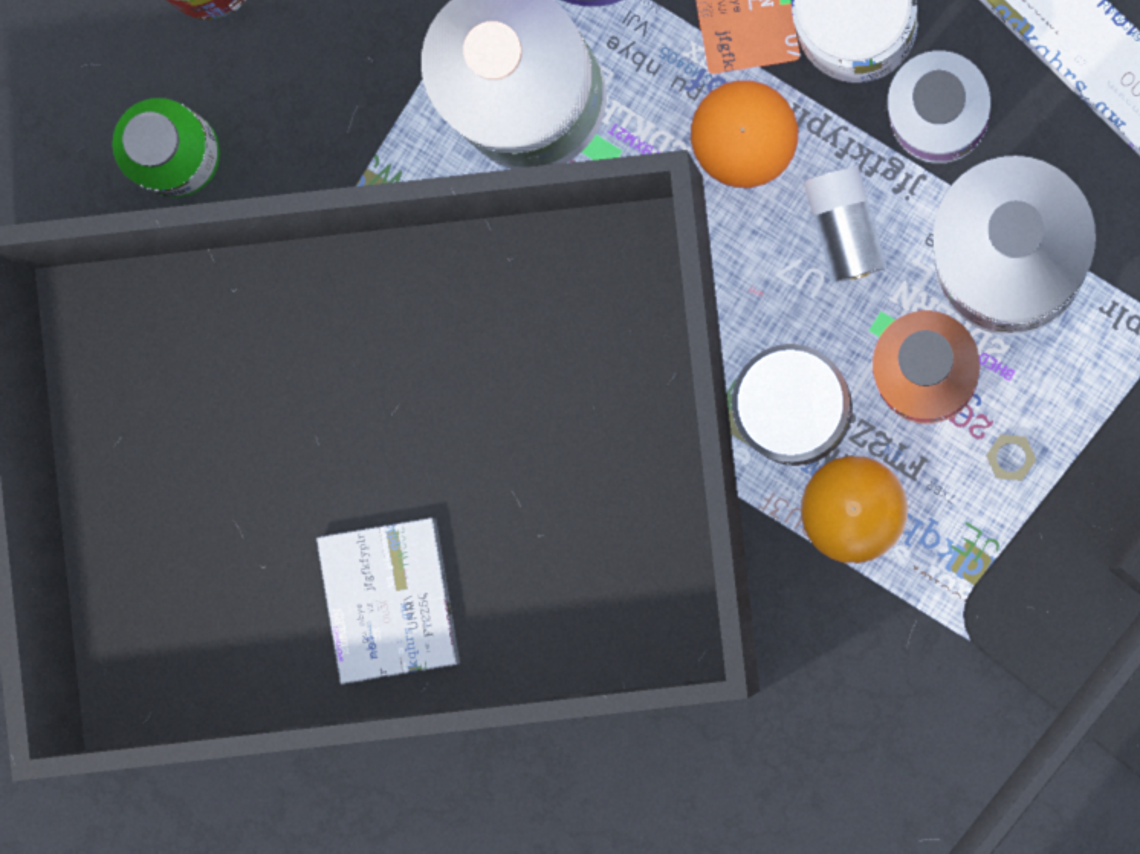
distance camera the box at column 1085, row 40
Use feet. 11.8 ft
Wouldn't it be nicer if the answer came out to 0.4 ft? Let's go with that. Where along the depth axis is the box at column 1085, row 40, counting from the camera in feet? 11.8 ft
